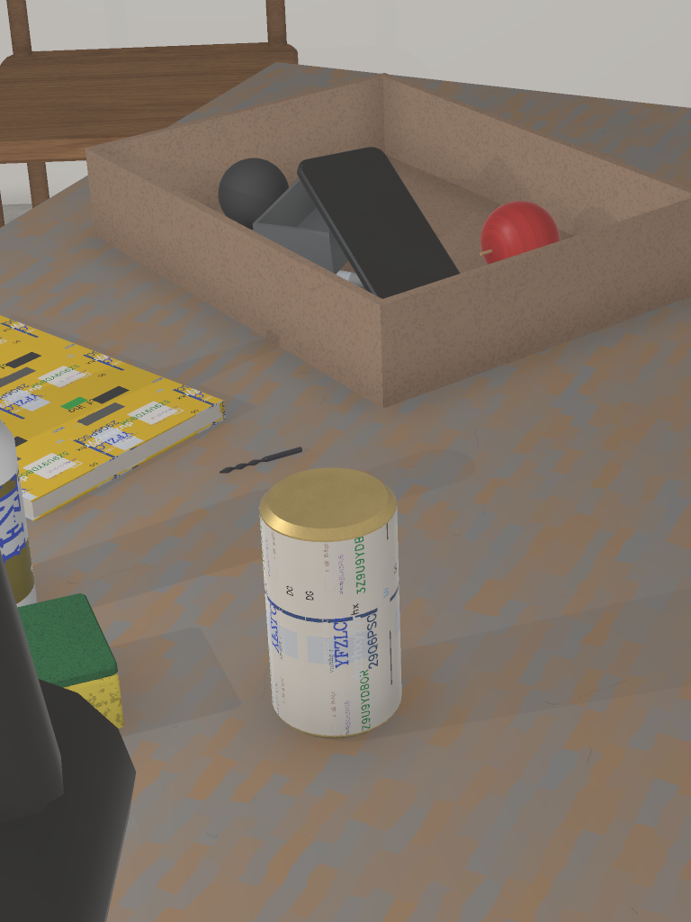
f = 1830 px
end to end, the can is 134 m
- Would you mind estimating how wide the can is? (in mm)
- I'd say 64 millimetres.
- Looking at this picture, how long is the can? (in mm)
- About 134 millimetres, going by the photo. Is 134 m a typo?
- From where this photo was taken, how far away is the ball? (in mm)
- 1460 millimetres, roughly.
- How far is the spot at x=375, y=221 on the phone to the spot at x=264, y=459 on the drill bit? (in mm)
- About 272 millimetres apart.
